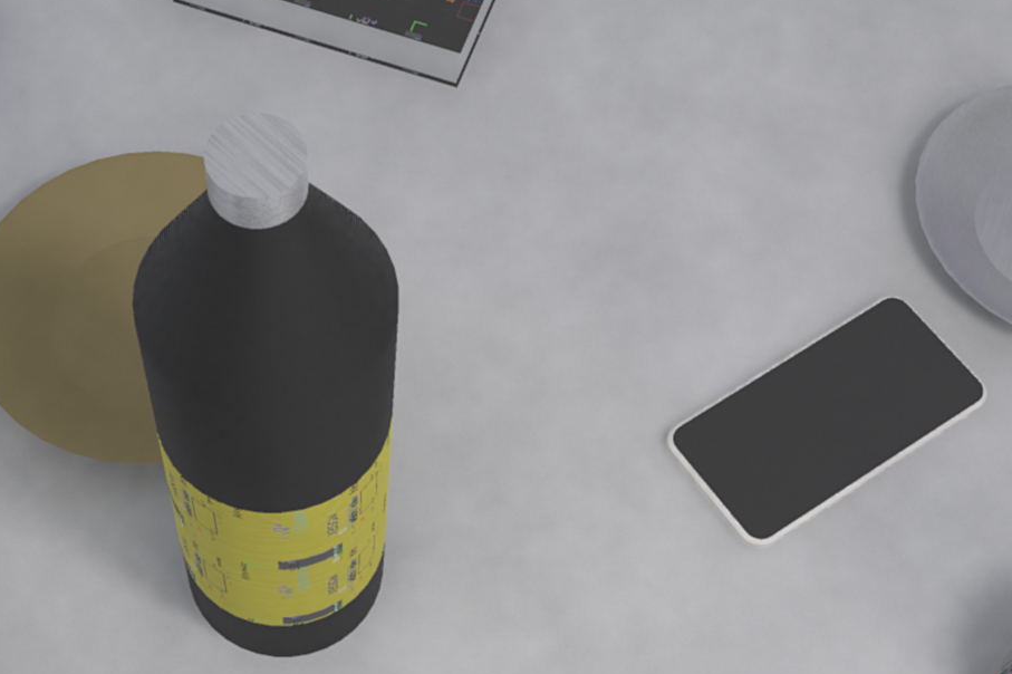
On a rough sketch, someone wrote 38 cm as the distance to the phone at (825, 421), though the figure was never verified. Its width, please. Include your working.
Depth ≈ 79.8 cm
Edge pixels: (785, 357), (867, 481)
Size in the image = sqrt((867 - 785)^2 + (481 - 357)^2) = 149 px
Focal length ≈ 1720 px
True size = depth * size in the image / focal length = 79.8 * 149 / 1720 = 6.9 cm
